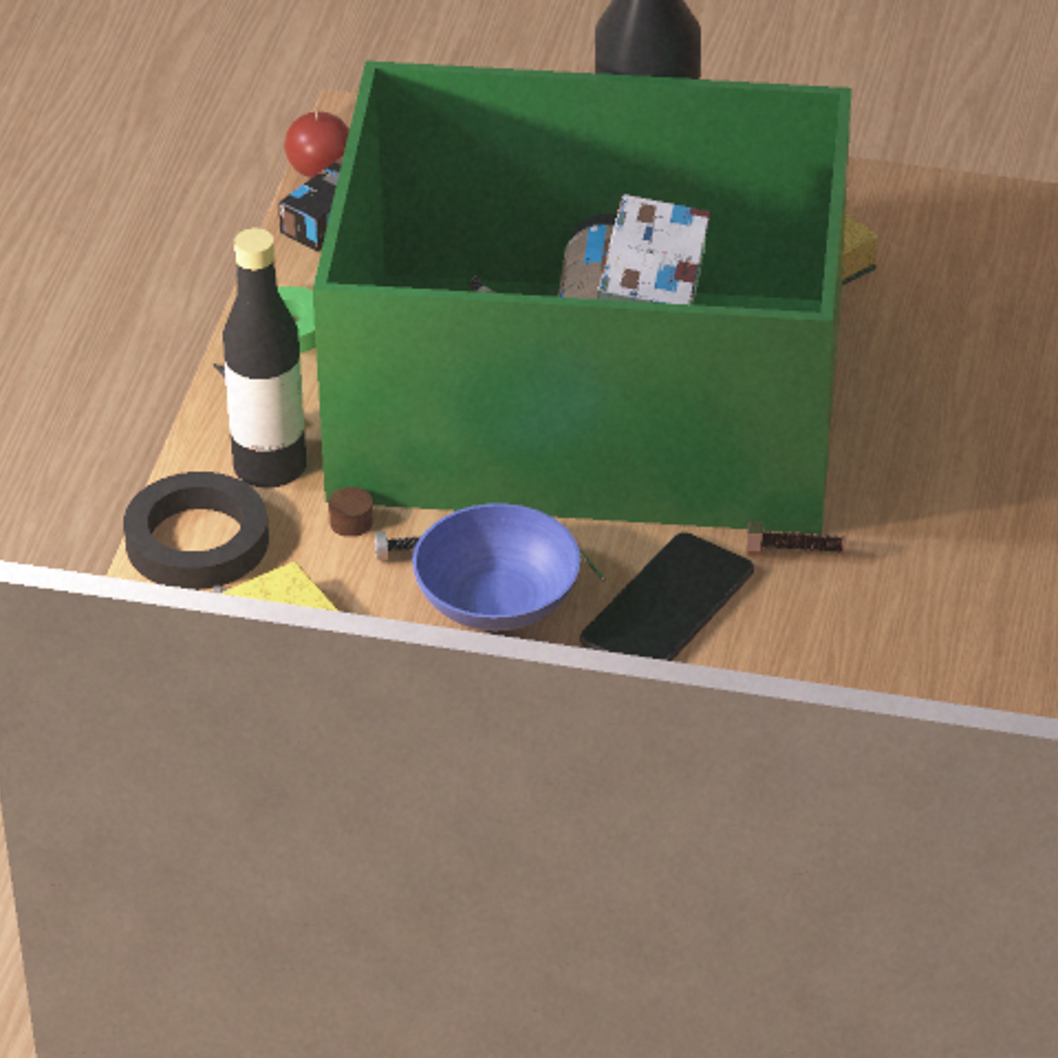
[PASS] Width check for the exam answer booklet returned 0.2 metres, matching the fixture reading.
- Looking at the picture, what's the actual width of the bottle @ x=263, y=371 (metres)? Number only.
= 0.06
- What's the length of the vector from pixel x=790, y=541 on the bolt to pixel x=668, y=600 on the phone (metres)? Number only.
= 0.11
